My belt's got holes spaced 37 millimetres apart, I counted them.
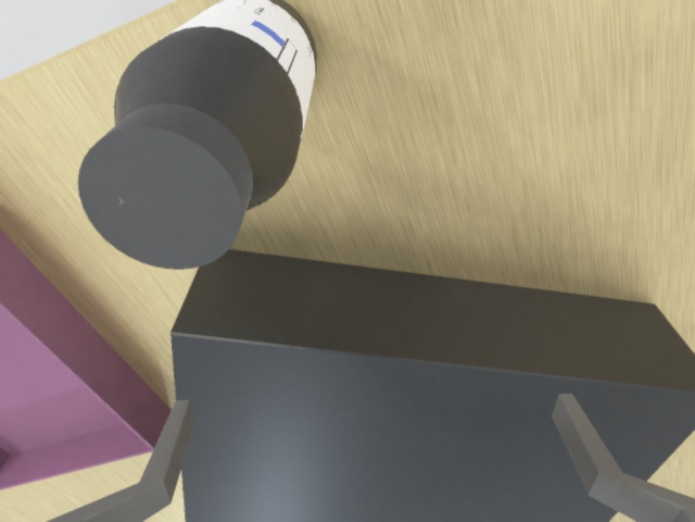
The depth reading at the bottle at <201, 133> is 87 millimetres.
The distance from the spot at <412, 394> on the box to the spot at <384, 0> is 157 millimetres.
